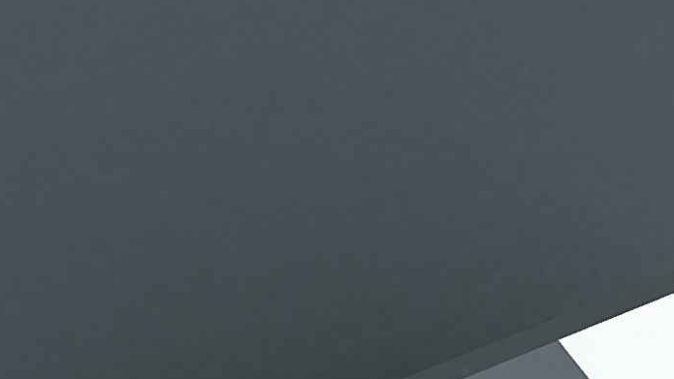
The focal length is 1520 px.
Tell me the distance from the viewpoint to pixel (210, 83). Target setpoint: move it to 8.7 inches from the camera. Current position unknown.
About 11.8 inches.
